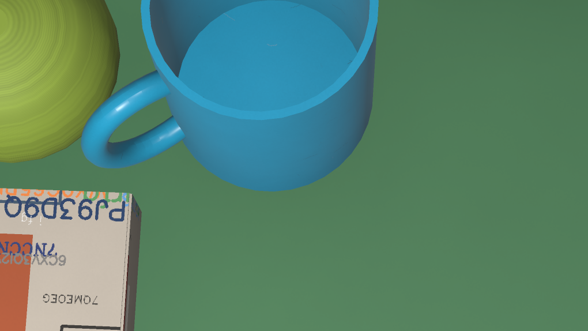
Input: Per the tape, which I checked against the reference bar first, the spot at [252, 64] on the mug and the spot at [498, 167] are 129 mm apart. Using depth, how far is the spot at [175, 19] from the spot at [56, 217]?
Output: 106 mm.
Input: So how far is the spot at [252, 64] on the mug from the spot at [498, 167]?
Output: 129 mm.
